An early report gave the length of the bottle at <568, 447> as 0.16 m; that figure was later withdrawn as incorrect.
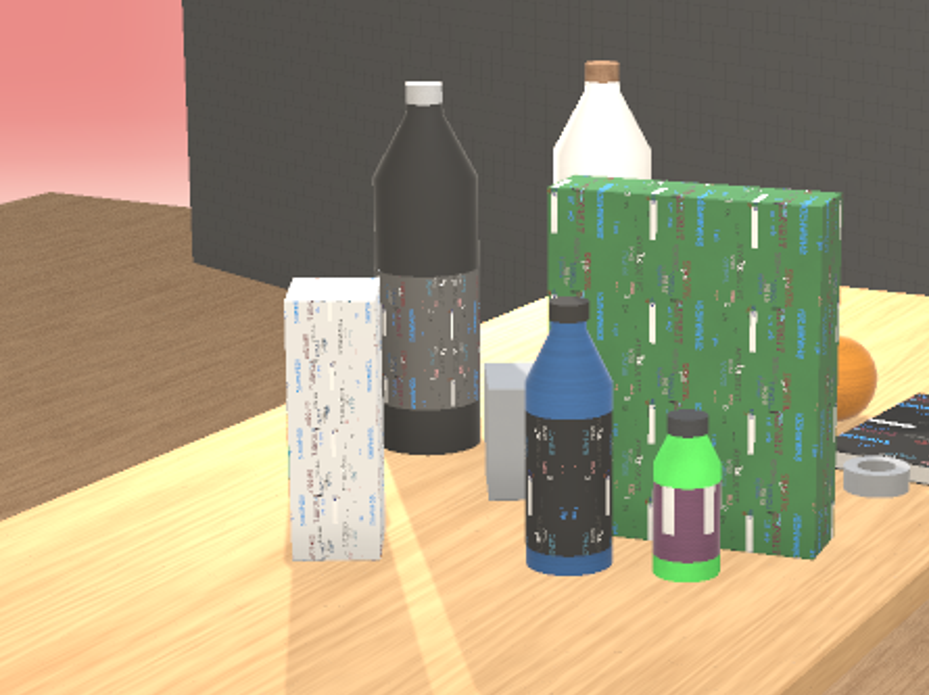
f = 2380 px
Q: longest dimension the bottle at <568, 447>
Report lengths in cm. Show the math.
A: Distance ≈ 171.6 cm
Edge pixels: (568, 297), (568, 574)
Size in the image = 574 - 297 = 277 px
Real size = distance × size in the image / focal length = 171.6 × 277 / 2380 = 20.0 cm
